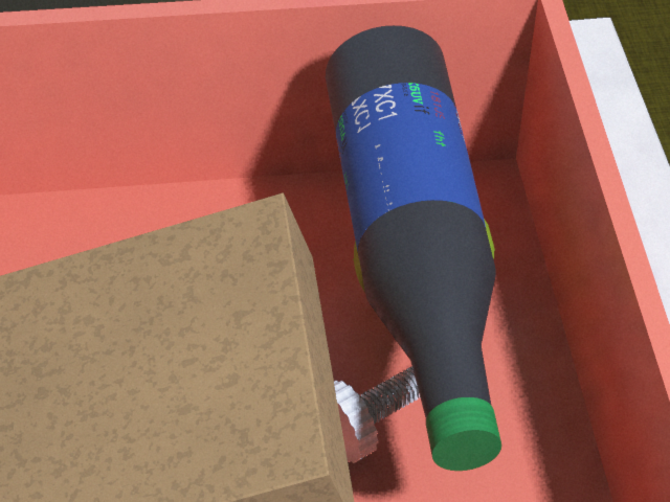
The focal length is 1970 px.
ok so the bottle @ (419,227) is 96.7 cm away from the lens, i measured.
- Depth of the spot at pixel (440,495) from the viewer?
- About 102.7 cm.
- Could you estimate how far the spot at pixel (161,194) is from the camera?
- About 117.1 cm.
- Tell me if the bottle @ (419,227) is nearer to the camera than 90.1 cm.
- No.
